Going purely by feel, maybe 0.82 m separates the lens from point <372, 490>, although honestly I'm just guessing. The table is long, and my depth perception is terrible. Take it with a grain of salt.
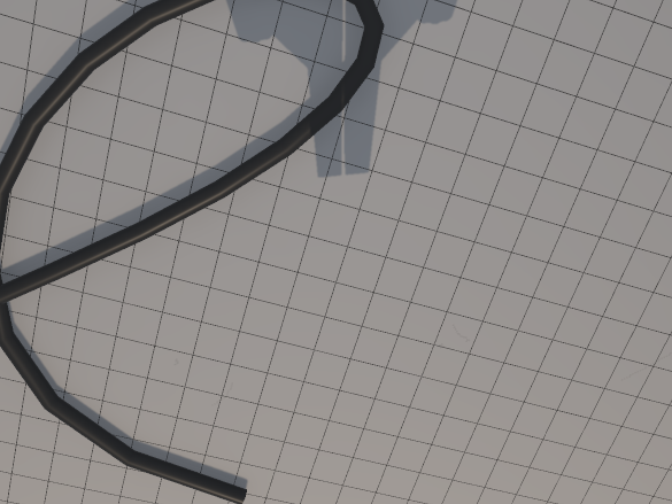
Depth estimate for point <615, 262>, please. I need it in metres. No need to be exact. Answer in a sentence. Its depth is about 0.22 m.
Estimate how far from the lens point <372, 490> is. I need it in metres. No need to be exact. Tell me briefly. Looks like 0.25 m.
